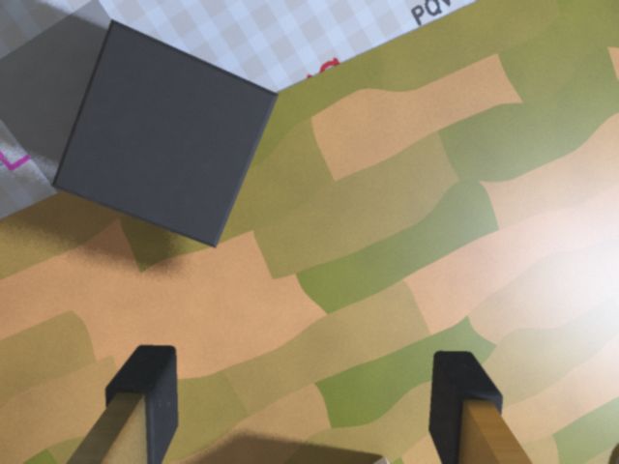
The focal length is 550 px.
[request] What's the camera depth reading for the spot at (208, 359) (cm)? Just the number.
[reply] 18
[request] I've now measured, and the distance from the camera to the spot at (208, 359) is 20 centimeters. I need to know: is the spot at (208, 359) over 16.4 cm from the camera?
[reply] Yes.
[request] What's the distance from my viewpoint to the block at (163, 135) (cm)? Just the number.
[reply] 14
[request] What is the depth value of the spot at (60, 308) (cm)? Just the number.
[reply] 18.9
